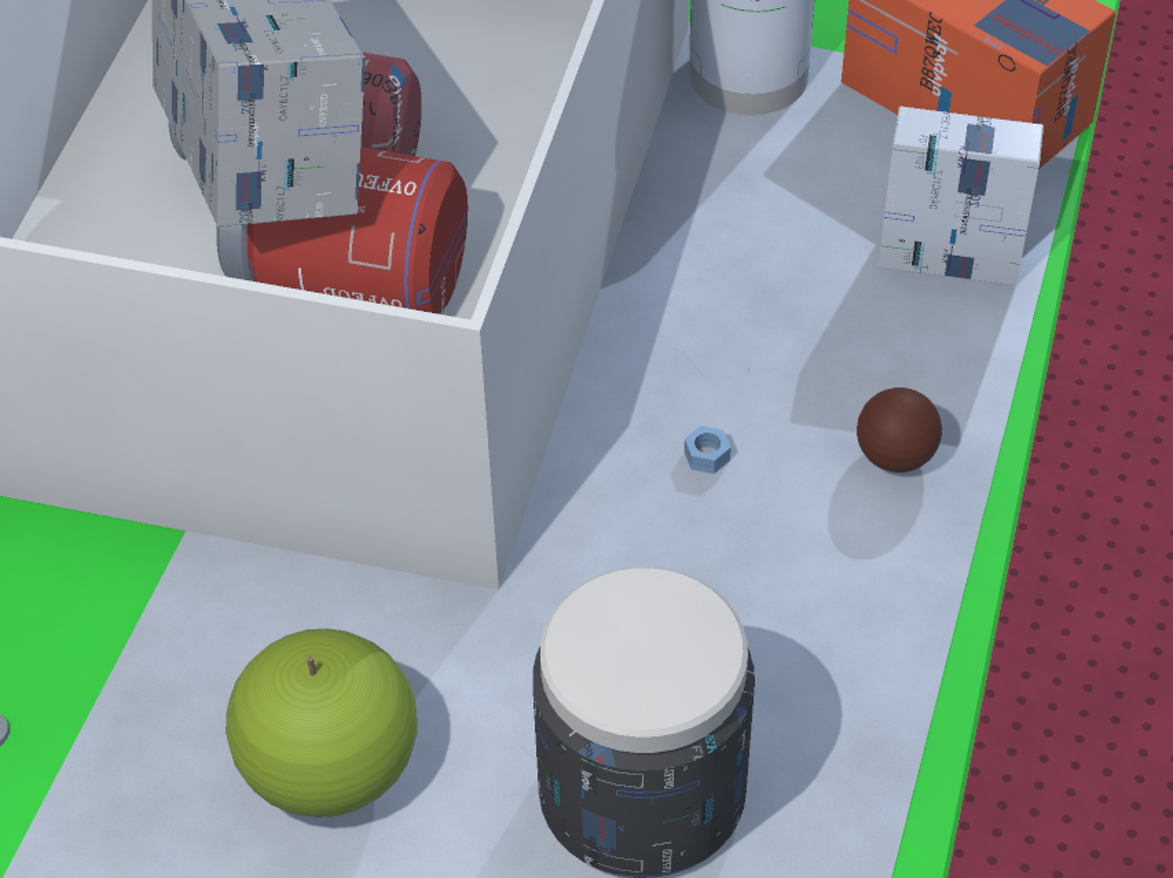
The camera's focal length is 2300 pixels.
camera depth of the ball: 105.1 cm
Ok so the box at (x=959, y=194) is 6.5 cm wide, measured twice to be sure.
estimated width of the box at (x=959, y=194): 6.5 cm
